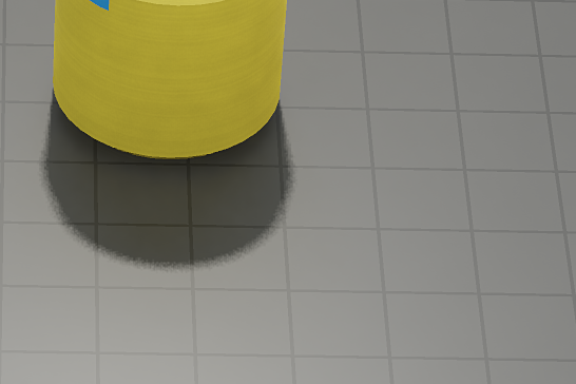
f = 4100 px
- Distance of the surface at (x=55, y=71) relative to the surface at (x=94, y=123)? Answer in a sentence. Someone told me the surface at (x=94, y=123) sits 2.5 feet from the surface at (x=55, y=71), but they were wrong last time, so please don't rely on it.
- As the crow flies, the surface at (x=94, y=123) to the surface at (x=55, y=71) is 0.1 feet.
